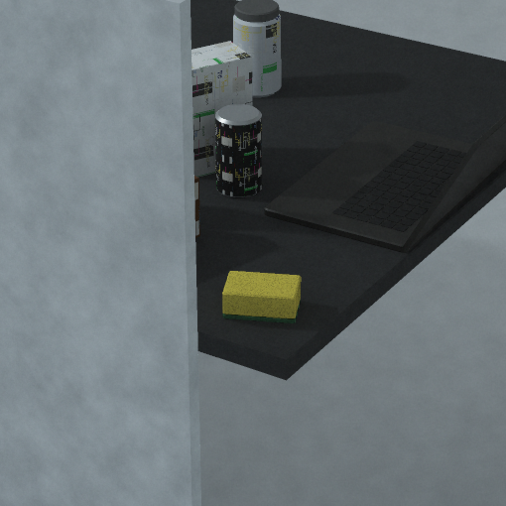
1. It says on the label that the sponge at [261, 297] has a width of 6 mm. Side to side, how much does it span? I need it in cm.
That 6 mm doesn't fit this picture. I'd estimate 6 cm.
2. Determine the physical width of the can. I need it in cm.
about 6 cm
